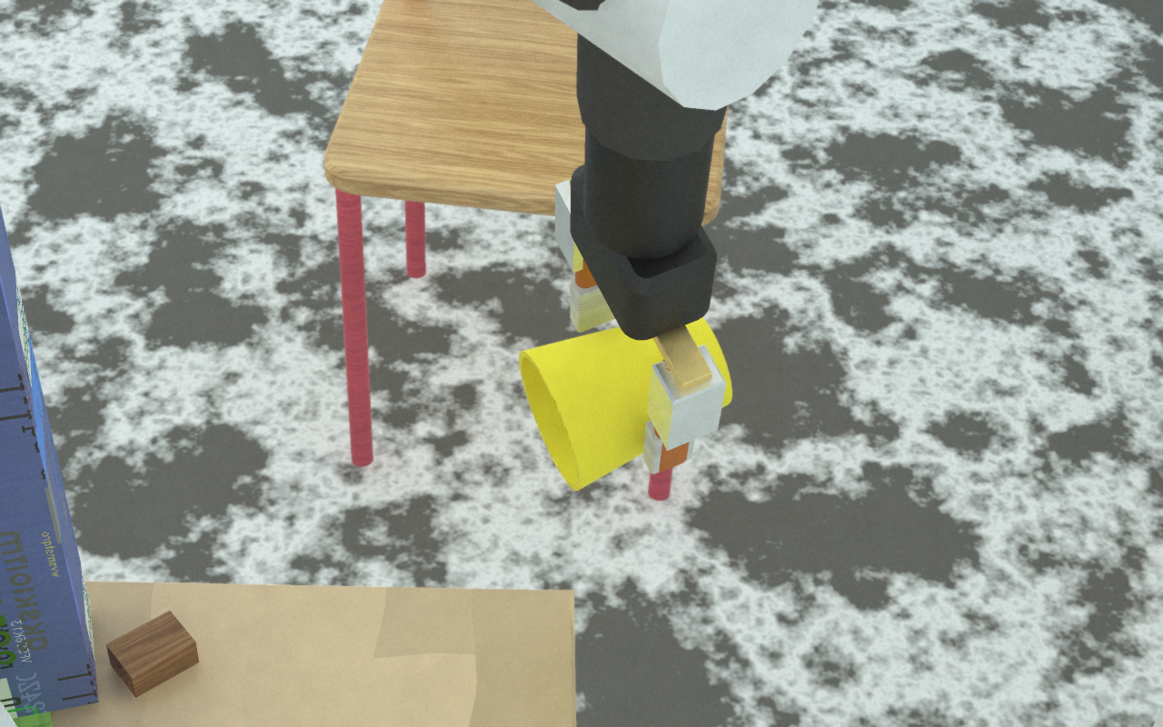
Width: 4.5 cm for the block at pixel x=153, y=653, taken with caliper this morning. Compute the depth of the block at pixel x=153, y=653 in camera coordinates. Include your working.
Real span ≈ 4.5 cm (as stated)
Opposite edges: (117, 673), (188, 633)
Span in pixels = √((188 − 117)² + (673 − 633)²) = 81 px
Focal length ≈ 1710 px
Depth = focal length × real span / span in pixels = 1710 × 4.5 / 81 = 95.0 cm
